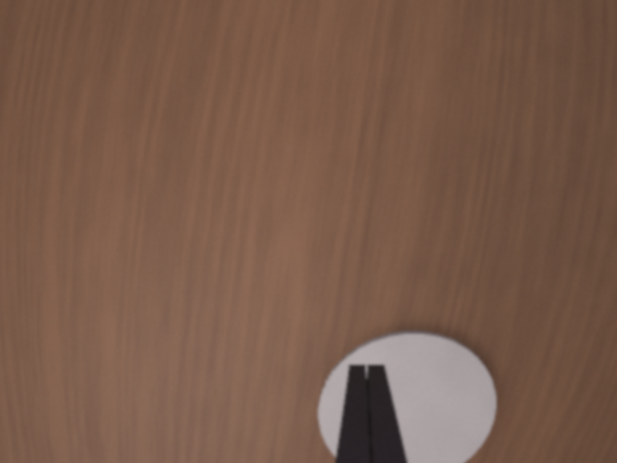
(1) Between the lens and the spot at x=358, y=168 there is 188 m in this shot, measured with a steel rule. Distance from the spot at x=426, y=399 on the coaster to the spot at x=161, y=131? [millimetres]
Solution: Roughly 177 mm.
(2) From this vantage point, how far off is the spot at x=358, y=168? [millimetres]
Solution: Roughly 188 mm. The 188 m figure must have the wrong number or unit.
